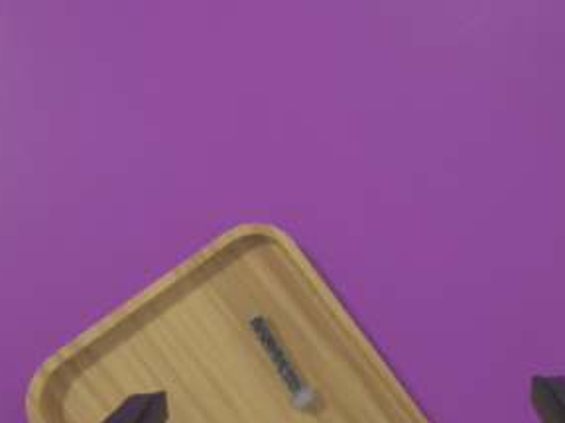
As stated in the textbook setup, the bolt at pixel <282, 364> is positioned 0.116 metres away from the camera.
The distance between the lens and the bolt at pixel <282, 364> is 0.116 metres.
